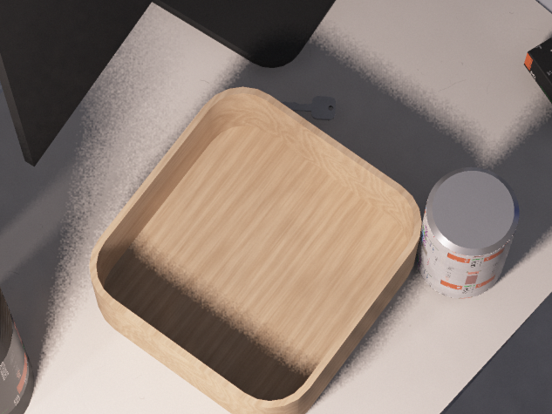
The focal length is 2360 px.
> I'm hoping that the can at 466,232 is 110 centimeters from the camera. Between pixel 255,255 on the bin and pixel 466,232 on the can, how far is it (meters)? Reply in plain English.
About 0.19 meters, straight-line.
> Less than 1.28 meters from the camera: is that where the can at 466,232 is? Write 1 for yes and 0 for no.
0
